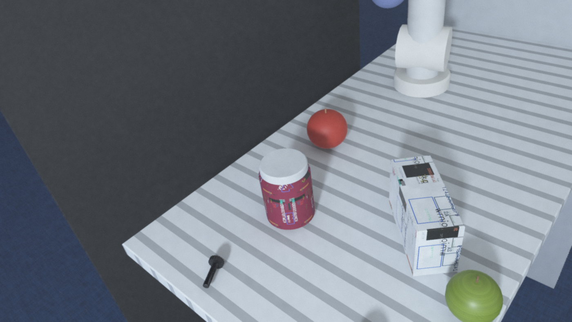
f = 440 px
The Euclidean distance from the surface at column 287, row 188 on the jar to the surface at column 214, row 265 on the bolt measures 16 cm.
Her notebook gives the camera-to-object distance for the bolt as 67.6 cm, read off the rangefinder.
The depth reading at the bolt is 67.6 cm.
